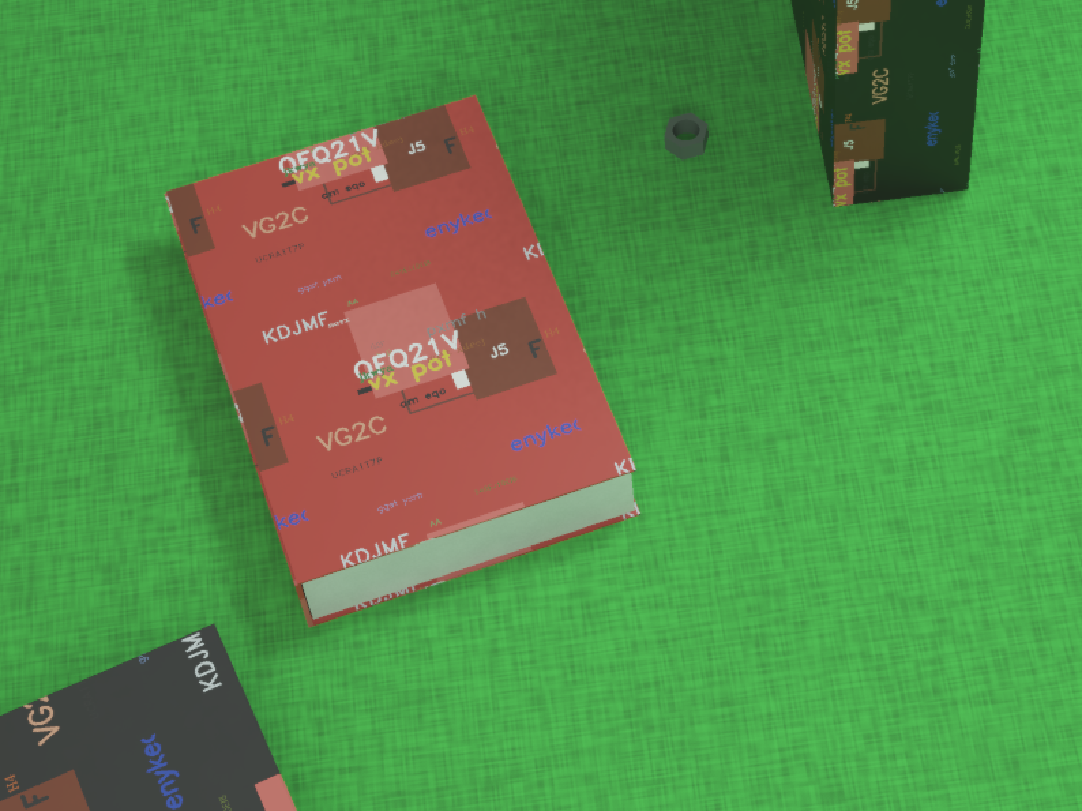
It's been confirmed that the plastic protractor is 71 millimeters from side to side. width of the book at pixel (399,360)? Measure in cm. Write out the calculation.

Depth ≈ 98.4 cm
Edge pixels: (236, 410), (563, 300)
Apparent span = √((563 - 236)² + (410 - 300)²) = 345 px
Focal length ≈ 2640 px
Actual span = depth · apparent span / focal length = 98.4 · 345 / 2640 = 12.9 cm
